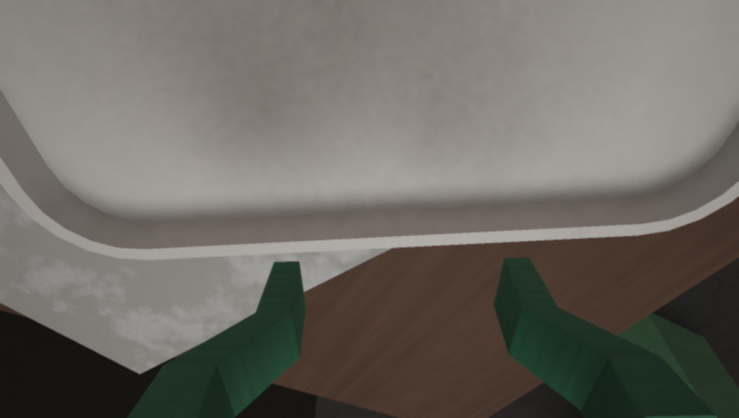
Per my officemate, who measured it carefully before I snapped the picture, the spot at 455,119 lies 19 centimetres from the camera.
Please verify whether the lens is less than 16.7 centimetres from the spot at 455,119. no
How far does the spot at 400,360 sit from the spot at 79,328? 20.9 centimetres
